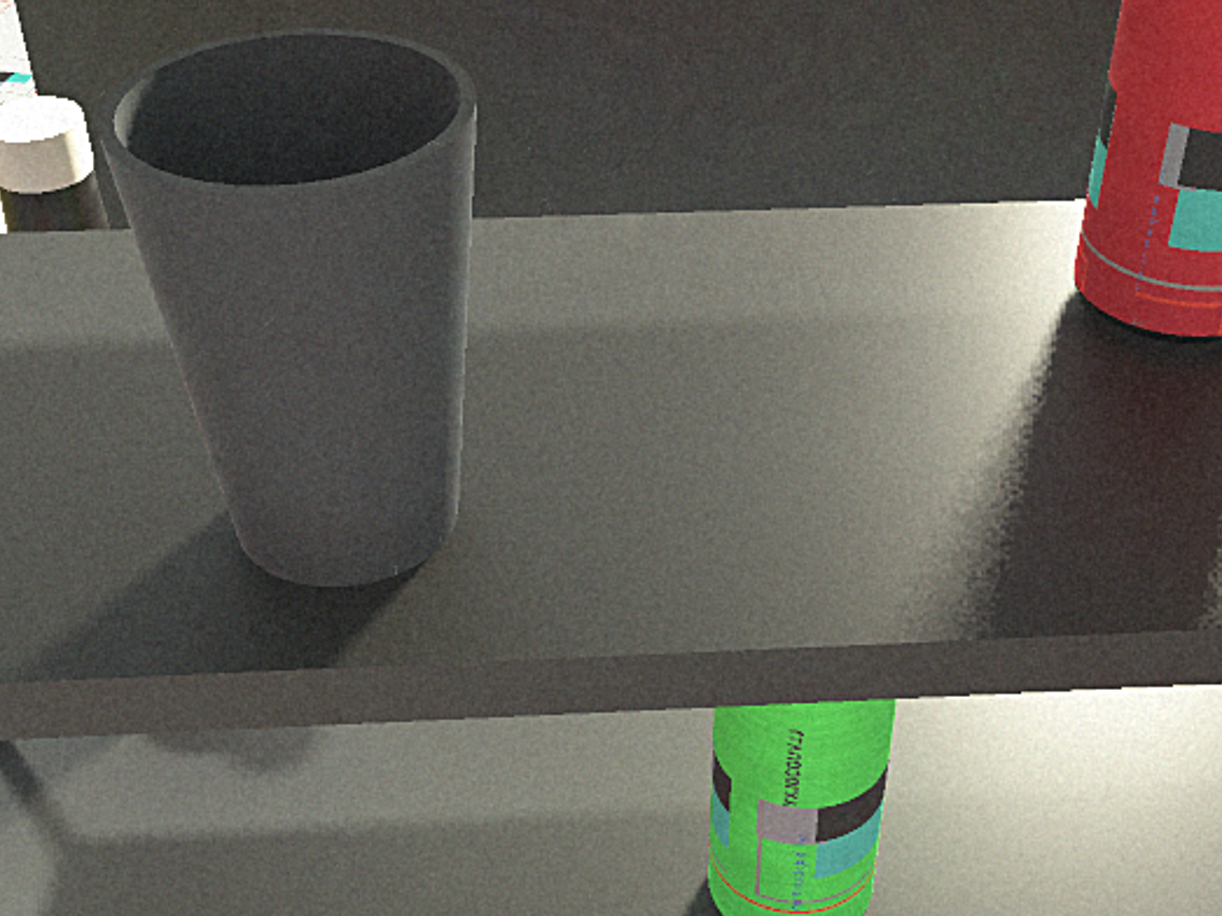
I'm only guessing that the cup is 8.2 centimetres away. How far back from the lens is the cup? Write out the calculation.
Physical size ≈ 5.9 cm
Endpoints: (160, 307), (466, 307)
Apparent size = 466 − 160 = 306 px
Focal length ≈ 1690 px
Distance from the camera = focal length × physical size / apparent size = 1690 × 5.9 / 306 = 32.6 cm
